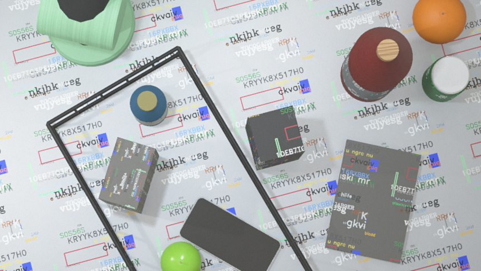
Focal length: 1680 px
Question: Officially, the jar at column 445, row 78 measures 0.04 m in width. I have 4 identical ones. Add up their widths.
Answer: It works out to 0.16 m.

